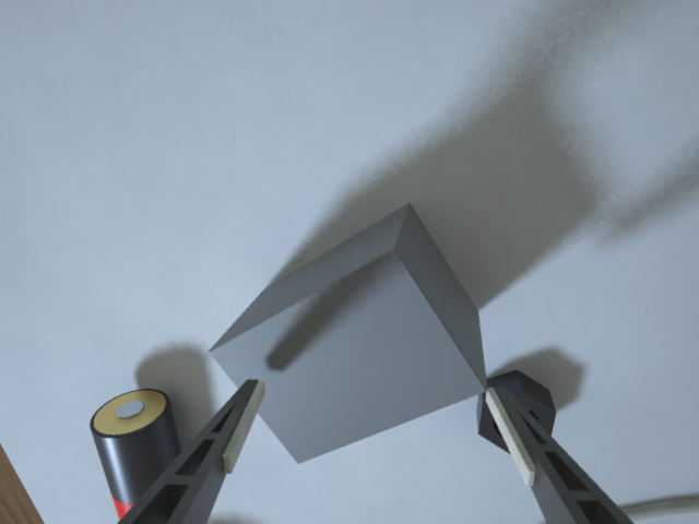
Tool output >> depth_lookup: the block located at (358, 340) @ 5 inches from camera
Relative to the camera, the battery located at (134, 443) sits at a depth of 7 inches.
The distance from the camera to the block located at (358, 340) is 5 inches.
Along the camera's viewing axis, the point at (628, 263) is 6 inches out.
